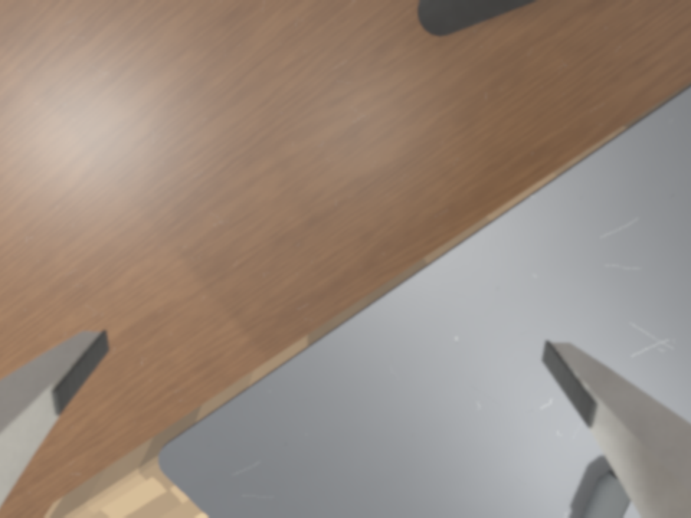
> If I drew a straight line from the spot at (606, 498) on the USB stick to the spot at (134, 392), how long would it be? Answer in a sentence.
That's roughly 45.9 in.
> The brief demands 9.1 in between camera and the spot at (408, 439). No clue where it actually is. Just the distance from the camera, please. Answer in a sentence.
The camera is 9.5 in from the spot at (408, 439).
